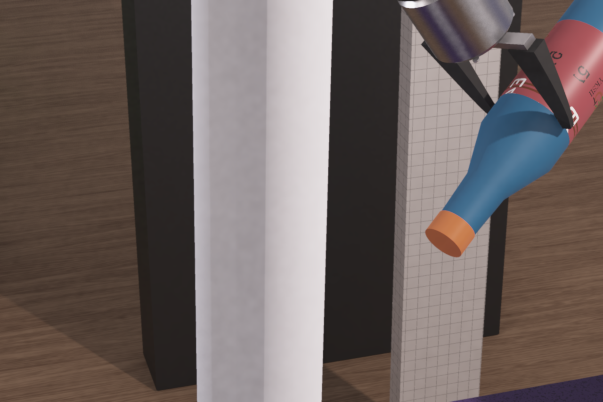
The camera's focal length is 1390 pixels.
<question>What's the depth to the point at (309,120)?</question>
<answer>Depth: 0.682m.</answer>
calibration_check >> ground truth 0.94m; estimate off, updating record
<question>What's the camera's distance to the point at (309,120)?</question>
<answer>0.94m, as you mentioned.</answer>
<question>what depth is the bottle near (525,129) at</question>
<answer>That's 1.325m.</answer>
